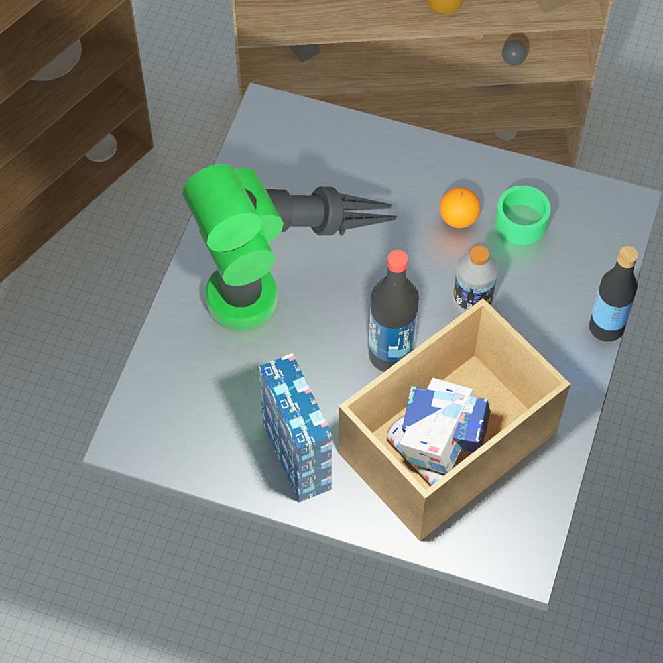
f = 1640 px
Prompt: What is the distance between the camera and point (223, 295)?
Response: About 276 centimeters.

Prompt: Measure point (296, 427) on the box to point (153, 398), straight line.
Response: About 35 centimeters.

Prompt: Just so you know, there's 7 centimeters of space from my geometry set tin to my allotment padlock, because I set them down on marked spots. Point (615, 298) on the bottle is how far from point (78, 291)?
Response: About 150 centimeters.

